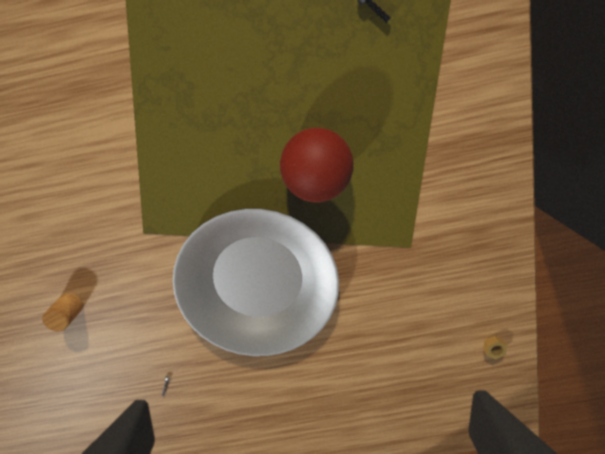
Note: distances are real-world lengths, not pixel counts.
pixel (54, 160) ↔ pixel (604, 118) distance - 86 cm
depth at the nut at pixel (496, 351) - 46 cm
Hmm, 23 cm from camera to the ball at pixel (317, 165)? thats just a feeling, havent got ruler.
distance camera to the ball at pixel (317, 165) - 33 cm
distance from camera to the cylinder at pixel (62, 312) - 41 cm
